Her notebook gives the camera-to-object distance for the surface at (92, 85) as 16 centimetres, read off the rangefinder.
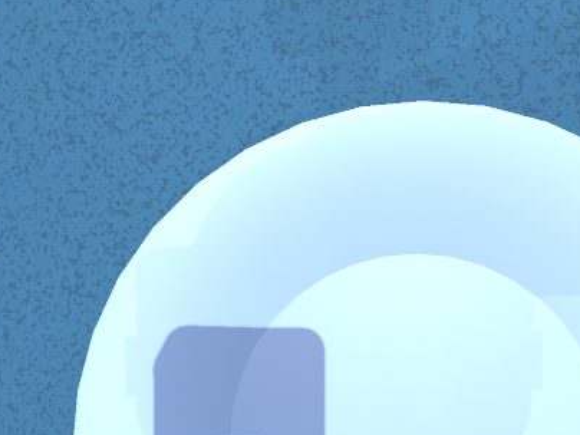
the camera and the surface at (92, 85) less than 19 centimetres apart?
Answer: Yes.
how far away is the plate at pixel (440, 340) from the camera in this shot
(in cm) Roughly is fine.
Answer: 15 centimetres.
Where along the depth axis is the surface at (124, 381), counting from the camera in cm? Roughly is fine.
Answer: 15 centimetres.
